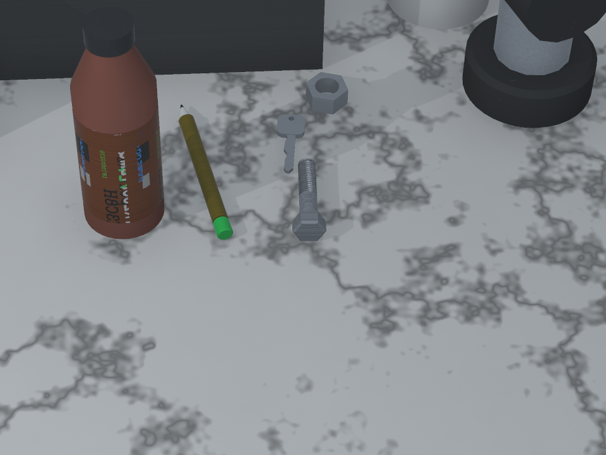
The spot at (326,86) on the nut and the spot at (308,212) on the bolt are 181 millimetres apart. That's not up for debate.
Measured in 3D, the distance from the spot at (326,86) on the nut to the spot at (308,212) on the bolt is 181 millimetres.
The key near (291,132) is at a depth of 1583 millimetres.
